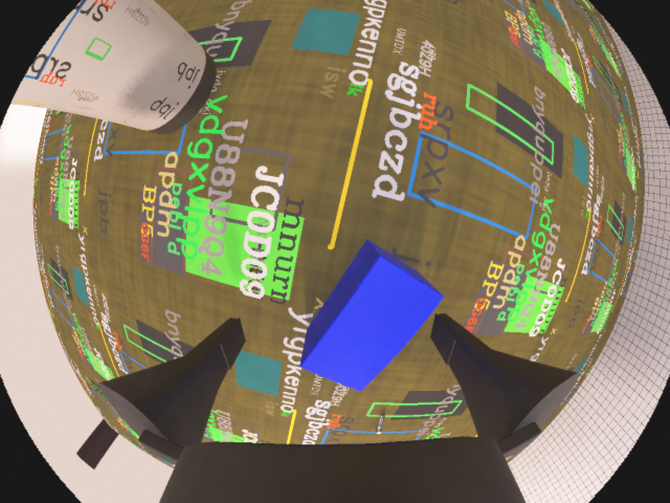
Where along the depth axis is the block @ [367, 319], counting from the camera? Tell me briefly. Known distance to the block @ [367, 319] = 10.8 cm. No need to estimate: it's 10.8 cm.
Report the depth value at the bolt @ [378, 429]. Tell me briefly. It's 18.5 cm away.
